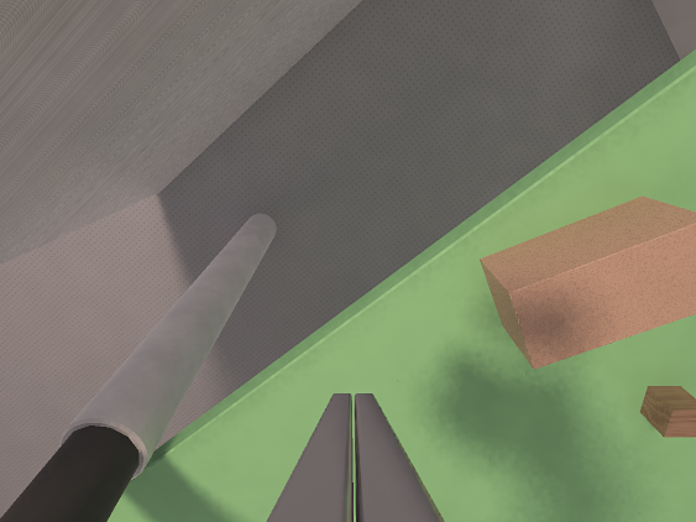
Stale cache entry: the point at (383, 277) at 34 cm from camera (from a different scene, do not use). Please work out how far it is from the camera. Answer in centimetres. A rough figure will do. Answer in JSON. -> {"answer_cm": 124}
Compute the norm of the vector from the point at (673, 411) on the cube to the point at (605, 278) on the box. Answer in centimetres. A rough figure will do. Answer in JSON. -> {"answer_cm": 20}
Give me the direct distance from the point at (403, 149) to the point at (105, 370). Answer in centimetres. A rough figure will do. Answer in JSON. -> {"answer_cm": 124}
